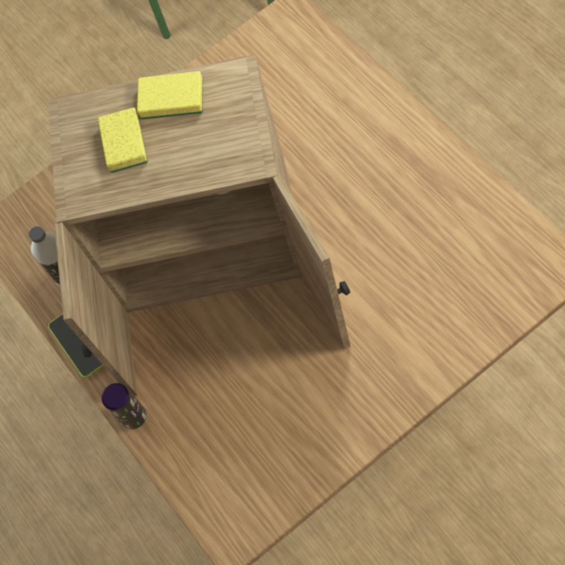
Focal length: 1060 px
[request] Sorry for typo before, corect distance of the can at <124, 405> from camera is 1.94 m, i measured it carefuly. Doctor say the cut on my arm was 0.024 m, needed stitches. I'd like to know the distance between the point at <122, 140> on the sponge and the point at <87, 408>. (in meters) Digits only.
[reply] 1.44
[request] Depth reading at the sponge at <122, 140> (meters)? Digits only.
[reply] 1.81
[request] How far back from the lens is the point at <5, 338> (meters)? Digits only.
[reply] 3.21
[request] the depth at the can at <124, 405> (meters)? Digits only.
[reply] 1.94
